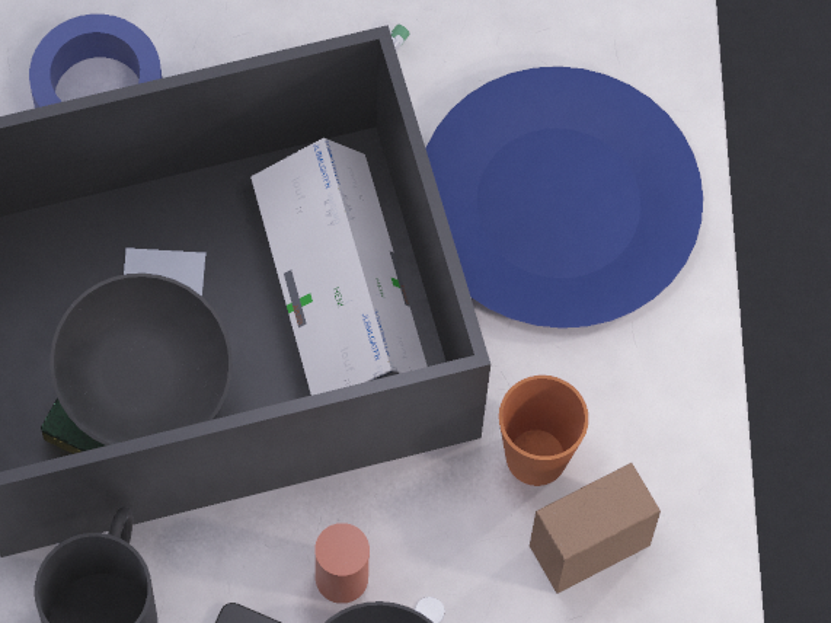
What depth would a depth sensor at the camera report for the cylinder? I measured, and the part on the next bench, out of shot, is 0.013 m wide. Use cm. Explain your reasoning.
Actual size ~ 4.2 cm
Endpoints: (315, 563), (368, 563)
Size in the image = 368 - 315 = 53 px
Focal length ~ 3140 px
Distance from the camera = focal length * actual size / size in the image = 3140 * 4.2 / 53 = 248.8 cm
